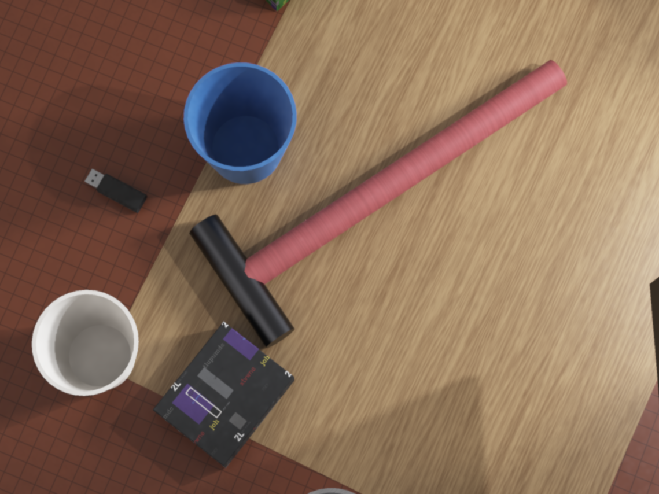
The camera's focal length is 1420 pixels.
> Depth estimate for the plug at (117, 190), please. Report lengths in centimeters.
113.1 centimeters
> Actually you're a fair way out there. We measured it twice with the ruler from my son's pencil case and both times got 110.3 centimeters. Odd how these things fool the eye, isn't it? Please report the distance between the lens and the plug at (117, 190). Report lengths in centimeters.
110.3 centimeters
